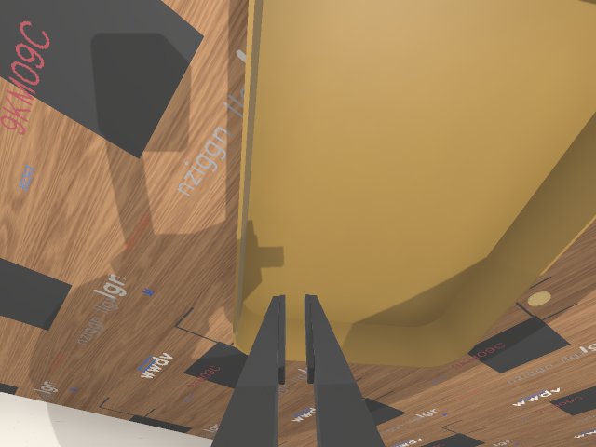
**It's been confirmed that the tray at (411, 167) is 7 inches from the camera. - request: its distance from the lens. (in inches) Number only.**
7

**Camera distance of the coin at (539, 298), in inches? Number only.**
10.3

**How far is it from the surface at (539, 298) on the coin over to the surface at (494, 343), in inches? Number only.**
3

